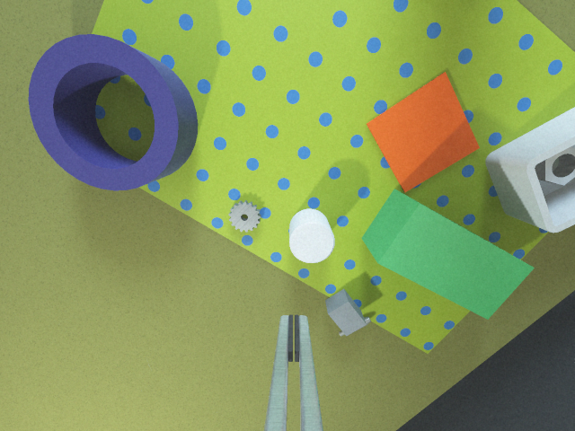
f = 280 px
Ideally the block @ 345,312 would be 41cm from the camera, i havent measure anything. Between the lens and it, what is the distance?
29.1cm
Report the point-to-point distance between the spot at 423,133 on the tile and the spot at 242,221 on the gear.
19cm
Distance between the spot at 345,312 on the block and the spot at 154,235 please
21.6cm
